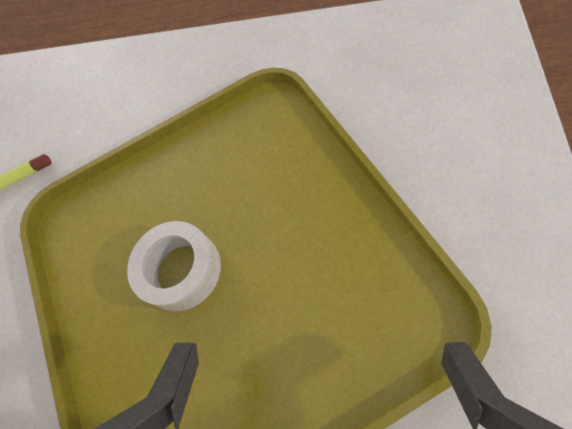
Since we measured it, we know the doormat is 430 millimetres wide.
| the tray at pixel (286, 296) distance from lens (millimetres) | 214 |
